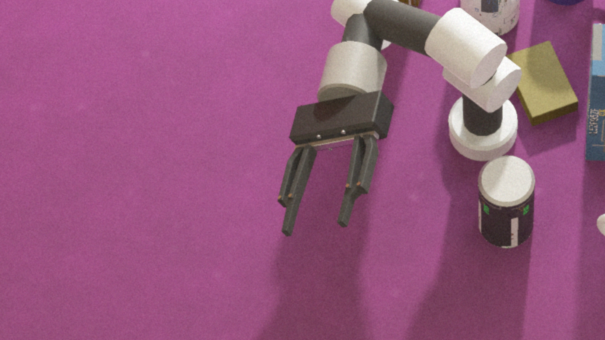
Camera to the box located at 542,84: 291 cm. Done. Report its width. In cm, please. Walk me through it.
Depth = 291.0 cm (your figure)
Edge pixels: (517, 94), (564, 72)
Apparent size = sqrt((564 - 517)^2 + (94 - 72)^2) = 52 px
Focal length ≈ 2270 px
True size = depth * apparent size / focal length = 291.0 * 52 / 2270 = 6.7 cm
